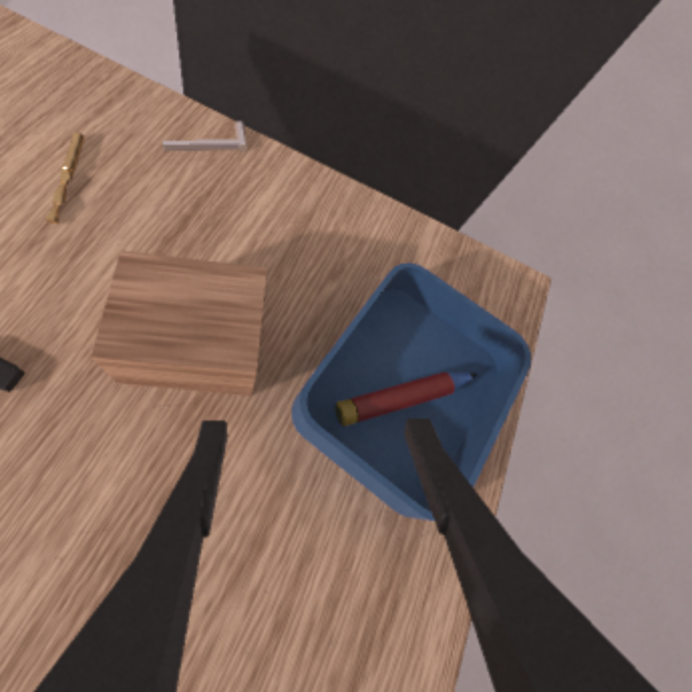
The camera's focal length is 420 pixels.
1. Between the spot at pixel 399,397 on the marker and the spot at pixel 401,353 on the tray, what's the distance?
approx 36 mm
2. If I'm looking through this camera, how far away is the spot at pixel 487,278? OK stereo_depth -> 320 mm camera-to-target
320 mm from the camera.
